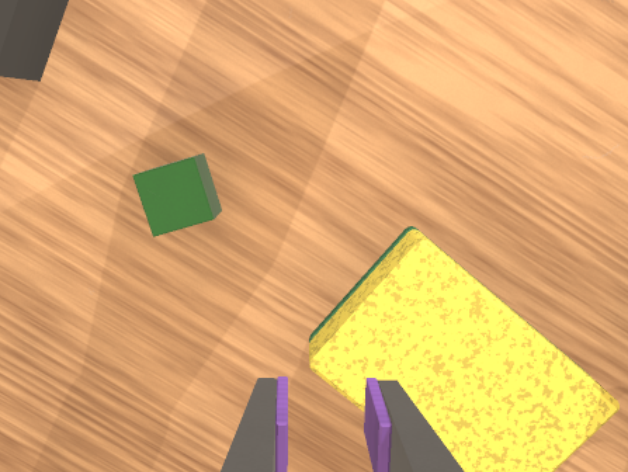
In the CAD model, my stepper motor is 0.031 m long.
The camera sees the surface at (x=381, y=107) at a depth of 0.232 m.
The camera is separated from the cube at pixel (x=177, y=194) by 0.215 m.
